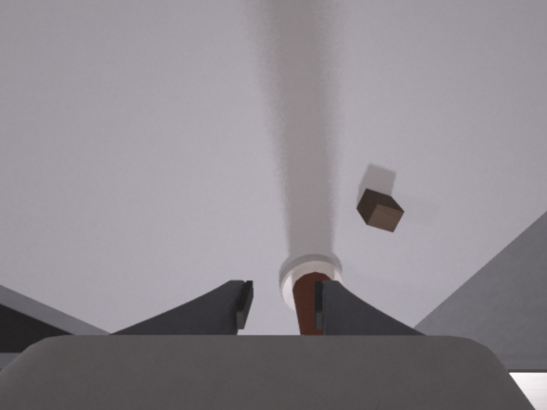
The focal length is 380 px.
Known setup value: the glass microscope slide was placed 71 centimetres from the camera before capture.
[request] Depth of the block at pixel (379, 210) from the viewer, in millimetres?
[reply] About 437 millimeters.
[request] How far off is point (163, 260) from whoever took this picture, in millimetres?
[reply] About 496 millimeters.
